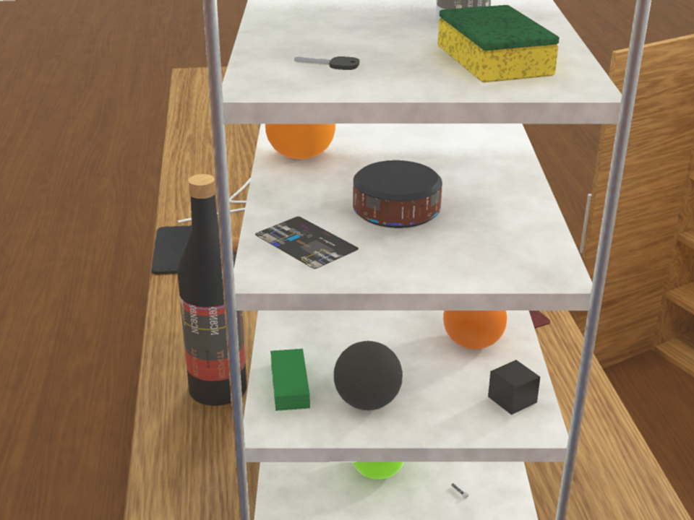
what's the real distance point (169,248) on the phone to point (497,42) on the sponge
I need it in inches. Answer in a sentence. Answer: Going straight from point (169,248) on the phone to point (497,42) on the sponge covers 37 in.
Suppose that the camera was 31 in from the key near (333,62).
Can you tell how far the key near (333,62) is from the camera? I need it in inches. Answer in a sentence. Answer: The camera sees the key near (333,62) at a depth of 31 in.
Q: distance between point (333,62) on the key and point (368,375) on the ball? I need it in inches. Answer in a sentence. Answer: The segment joining point (333,62) on the key and point (368,375) on the ball has a length of 12 in.
